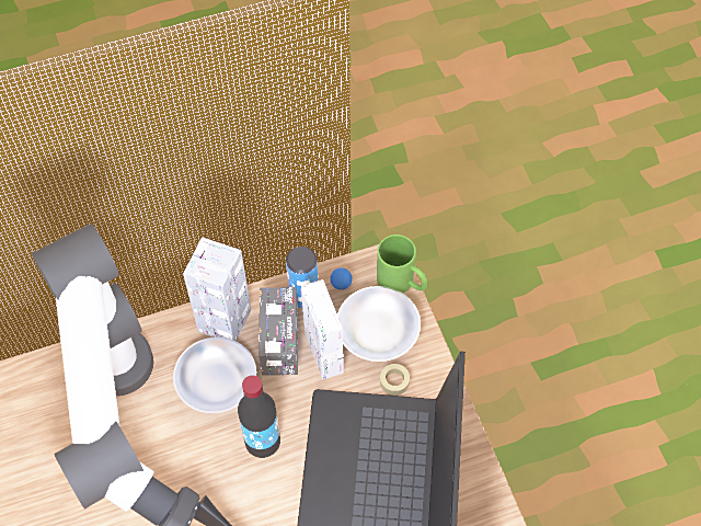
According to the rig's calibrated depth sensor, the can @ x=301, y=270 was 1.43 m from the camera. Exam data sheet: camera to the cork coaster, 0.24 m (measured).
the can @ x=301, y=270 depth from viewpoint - 1.43 m
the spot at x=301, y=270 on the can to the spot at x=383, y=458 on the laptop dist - 0.25 m
